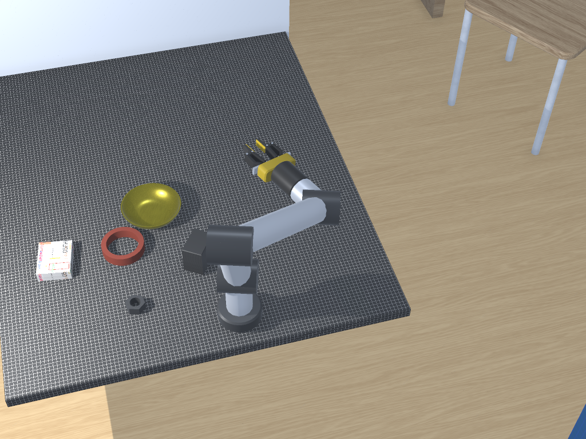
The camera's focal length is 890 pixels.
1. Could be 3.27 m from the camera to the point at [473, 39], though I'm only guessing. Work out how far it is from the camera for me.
~3.69 m
